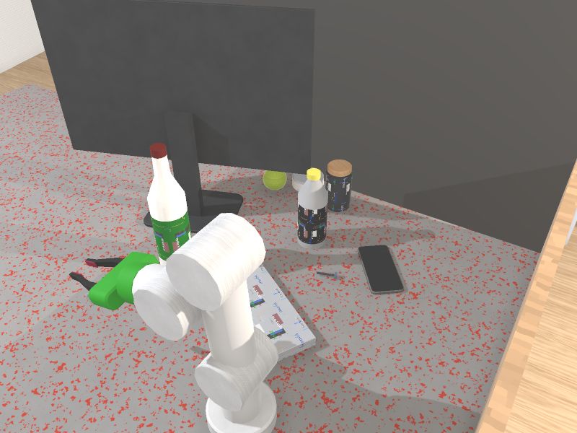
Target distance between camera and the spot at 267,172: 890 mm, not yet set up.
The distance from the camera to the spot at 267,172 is 1394 mm.
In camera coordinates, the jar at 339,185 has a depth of 1287 mm.
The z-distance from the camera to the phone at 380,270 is 1164 mm.
